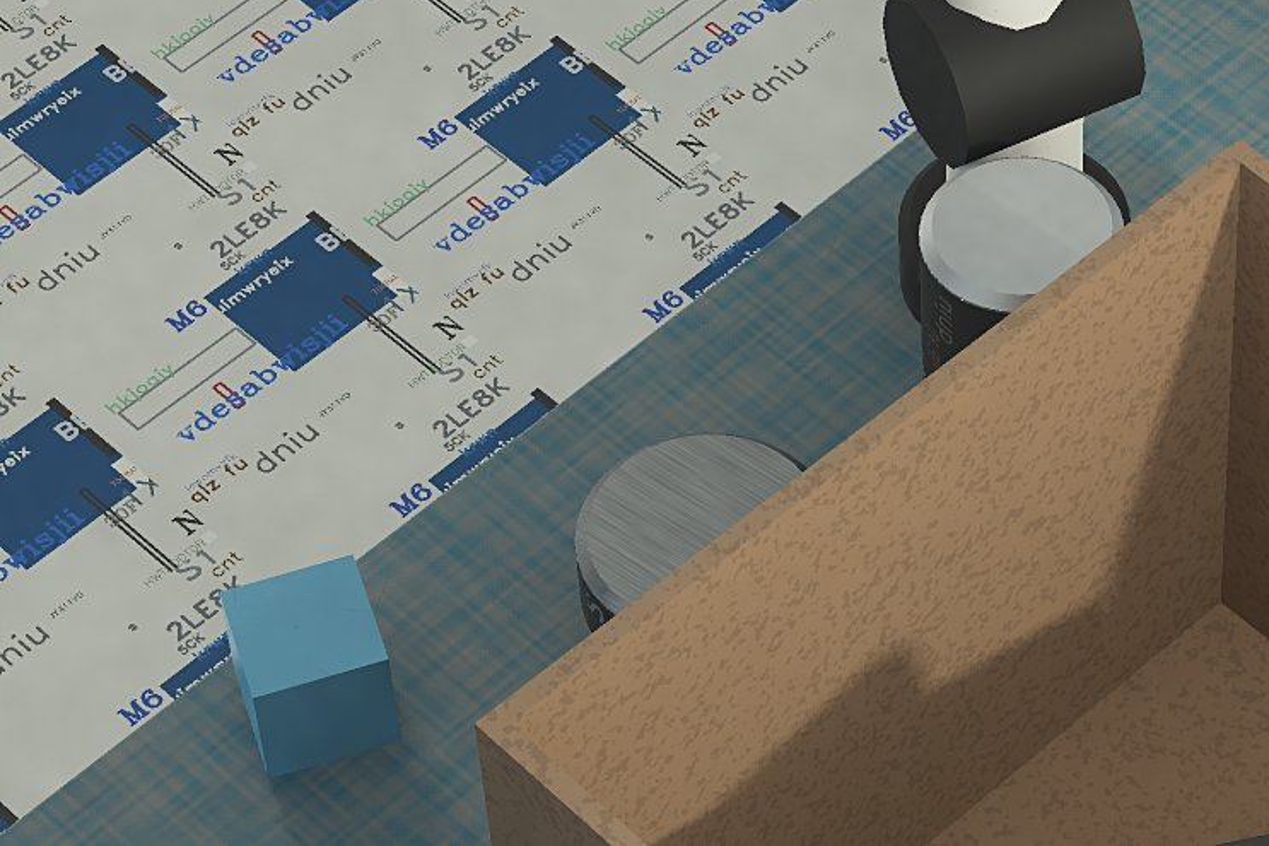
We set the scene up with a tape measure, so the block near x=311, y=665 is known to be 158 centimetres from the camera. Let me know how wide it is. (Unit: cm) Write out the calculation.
Distance ≈ 158.0 cm (given)
Endpoints: (239, 686), (383, 644)
Span in the image = √((383 − 239)² + (686 − 644)²) = 150 px
Focal length ≈ 5010 px
Actual span = distance × span in the image ÷ focal length = 158.0 × 150 ÷ 5010 = 4.7 cm
